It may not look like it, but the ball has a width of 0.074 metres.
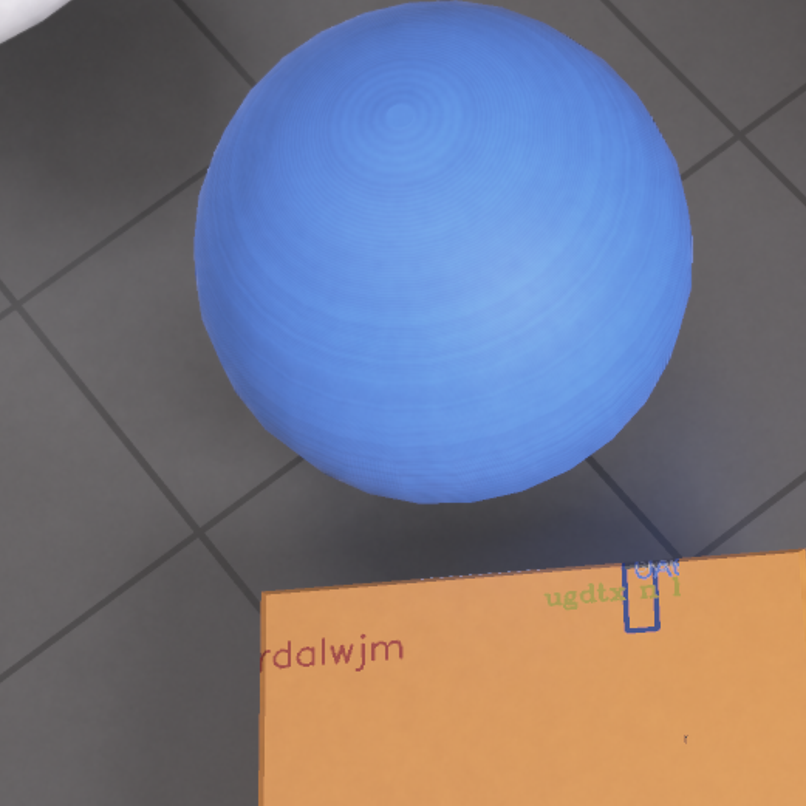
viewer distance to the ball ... 0.375 metres
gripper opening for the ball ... 0.074 metres
